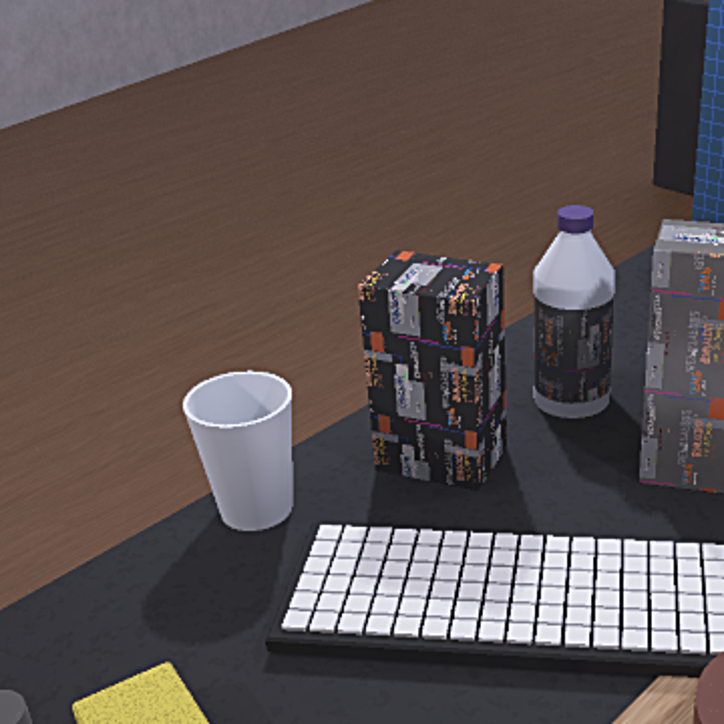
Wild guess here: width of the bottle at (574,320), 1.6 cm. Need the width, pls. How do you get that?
Depth ~ 95.2 cm
Opposite edges: (535, 311), (612, 311)
Apparent span = 612 - 535 = 77 px
Focal length ~ 1120 px
Real span = depth * apparent span / focal length = 95.2 * 77 / 1120 = 6.5 cm
